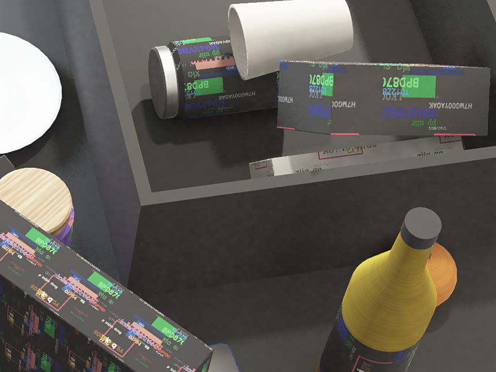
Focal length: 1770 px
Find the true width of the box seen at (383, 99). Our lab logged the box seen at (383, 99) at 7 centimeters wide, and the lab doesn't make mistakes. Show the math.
Actual size = 7.0 cm (from the question)
There's nothing to calculate: the width is 7.0 cm.
